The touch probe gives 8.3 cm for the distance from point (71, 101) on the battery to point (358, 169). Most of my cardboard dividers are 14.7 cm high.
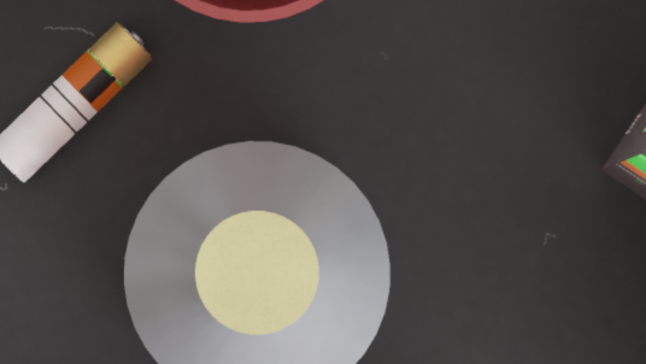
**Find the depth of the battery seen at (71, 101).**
111.9 cm

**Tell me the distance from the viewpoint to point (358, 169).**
113.4 cm

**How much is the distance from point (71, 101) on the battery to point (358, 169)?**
8.3 cm

